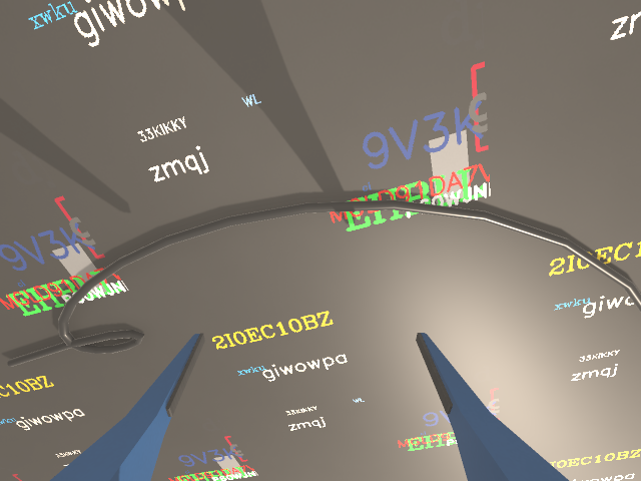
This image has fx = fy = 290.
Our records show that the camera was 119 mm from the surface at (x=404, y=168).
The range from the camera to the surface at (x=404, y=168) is 119 mm.
